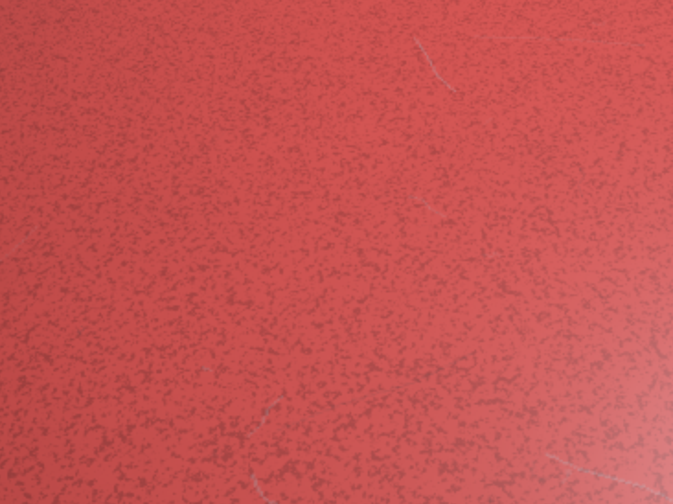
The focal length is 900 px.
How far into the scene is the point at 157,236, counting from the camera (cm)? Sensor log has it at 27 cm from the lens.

27 cm.

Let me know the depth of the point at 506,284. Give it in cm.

23.7 cm.

